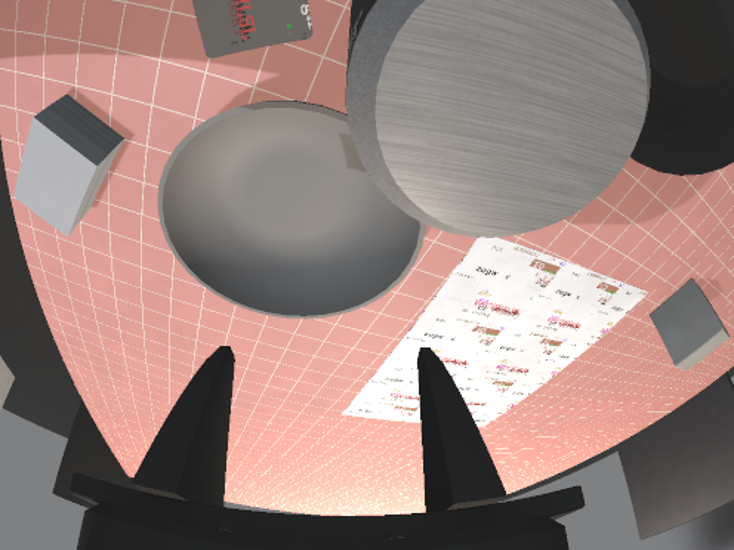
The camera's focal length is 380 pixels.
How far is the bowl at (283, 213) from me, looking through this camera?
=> 21.8 centimeters
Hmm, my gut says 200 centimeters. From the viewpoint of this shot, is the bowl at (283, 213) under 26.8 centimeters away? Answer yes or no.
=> yes
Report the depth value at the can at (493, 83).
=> 4.5 centimeters
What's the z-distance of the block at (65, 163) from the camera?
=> 15.1 centimeters
